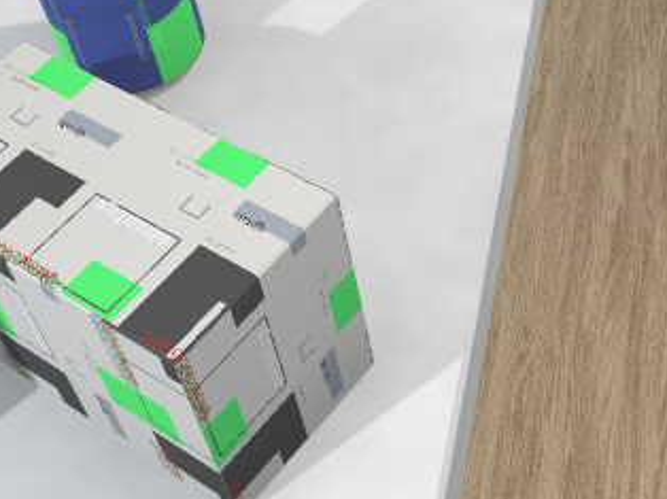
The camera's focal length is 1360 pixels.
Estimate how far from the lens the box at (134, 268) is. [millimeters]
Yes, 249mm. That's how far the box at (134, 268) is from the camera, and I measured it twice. 249mm
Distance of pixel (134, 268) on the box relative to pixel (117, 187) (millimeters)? 21mm
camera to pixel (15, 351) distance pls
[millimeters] 296mm
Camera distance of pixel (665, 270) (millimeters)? 1106mm
